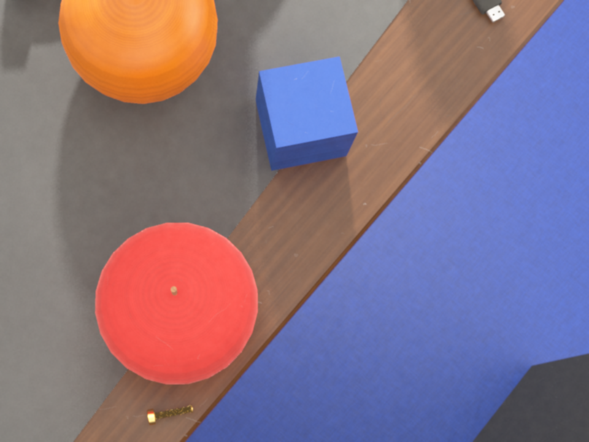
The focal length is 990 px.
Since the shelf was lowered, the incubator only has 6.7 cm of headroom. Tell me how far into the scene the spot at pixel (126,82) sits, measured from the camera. 46.7 cm
